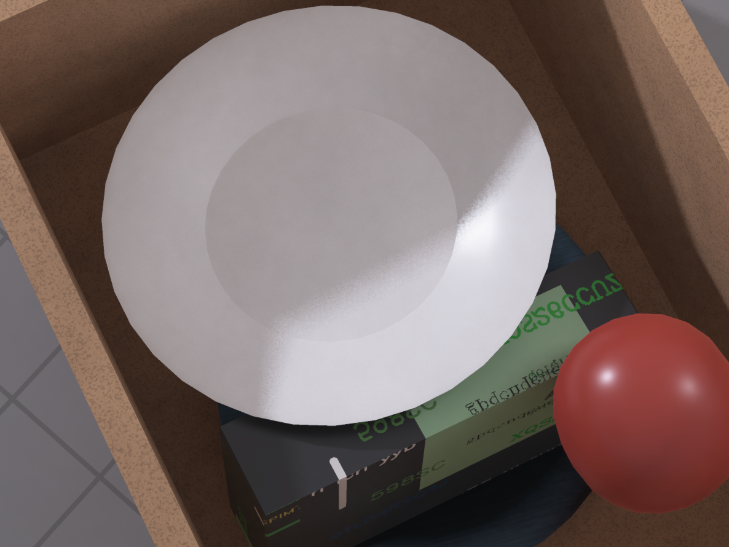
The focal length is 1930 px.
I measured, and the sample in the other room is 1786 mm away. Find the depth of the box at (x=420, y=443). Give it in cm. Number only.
73.4
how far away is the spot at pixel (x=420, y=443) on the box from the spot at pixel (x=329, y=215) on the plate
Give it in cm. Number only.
10.2
